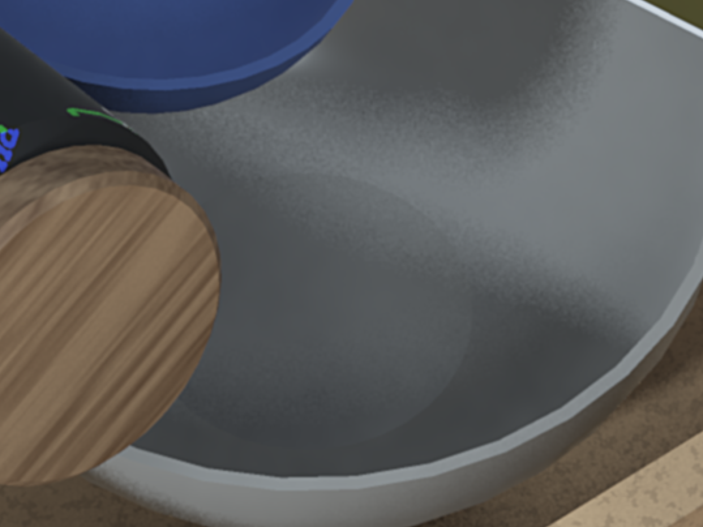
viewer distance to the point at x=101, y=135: 1.32 m.
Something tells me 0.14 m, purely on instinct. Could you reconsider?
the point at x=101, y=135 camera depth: 1.32 m.
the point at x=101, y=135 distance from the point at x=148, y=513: 0.15 m.
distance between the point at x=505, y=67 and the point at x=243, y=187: 0.06 m.
